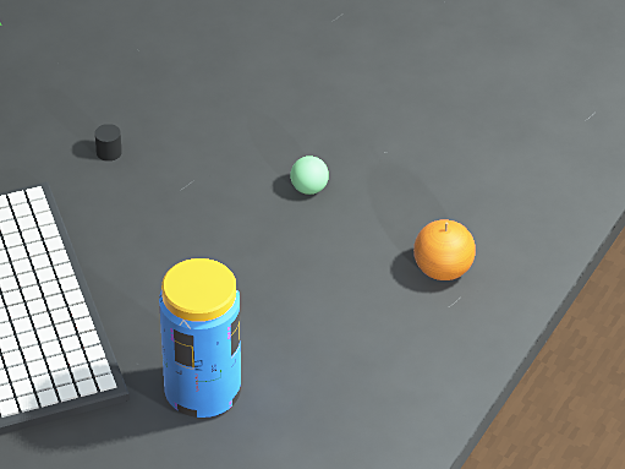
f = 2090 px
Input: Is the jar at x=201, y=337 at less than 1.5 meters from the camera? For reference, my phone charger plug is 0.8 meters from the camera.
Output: no
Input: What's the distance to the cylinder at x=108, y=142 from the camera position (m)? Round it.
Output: about 2.2 meters
